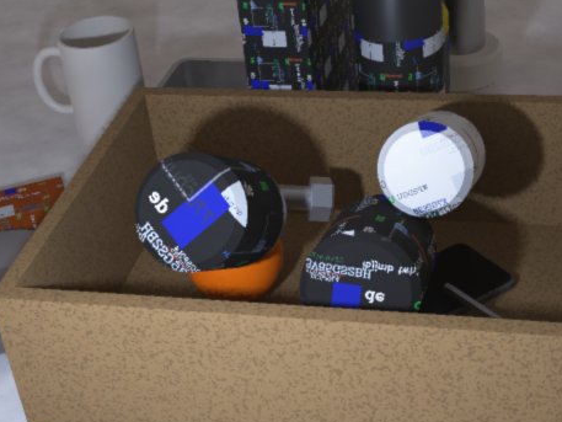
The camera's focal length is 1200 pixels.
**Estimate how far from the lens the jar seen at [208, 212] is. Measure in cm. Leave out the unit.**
80.7

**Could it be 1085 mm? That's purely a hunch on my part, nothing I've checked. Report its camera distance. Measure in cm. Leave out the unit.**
80.7

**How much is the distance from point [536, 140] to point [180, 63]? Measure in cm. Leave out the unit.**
42.6

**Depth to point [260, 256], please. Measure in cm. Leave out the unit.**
88.1

